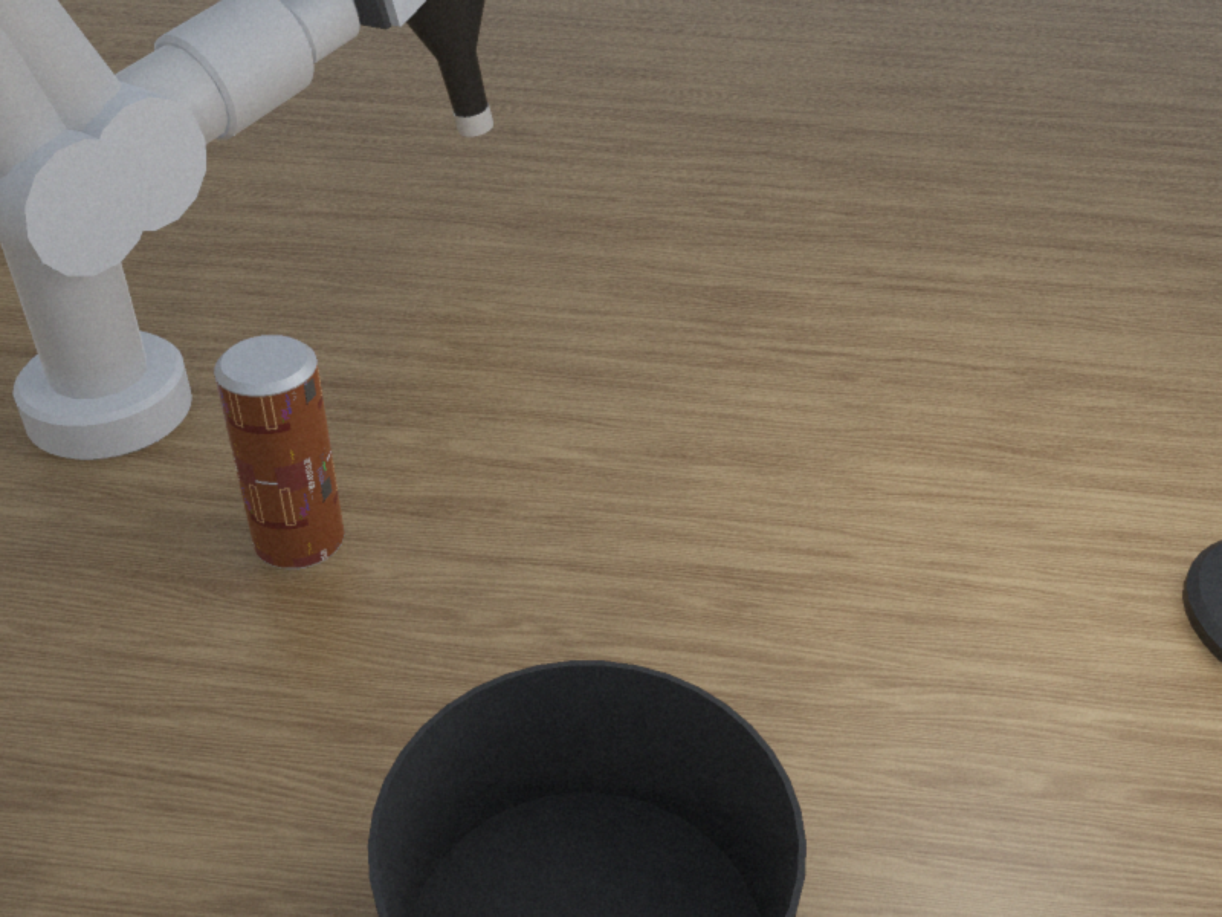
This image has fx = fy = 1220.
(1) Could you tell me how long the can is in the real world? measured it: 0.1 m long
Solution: 0.1 m
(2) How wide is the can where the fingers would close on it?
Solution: 0.038 m
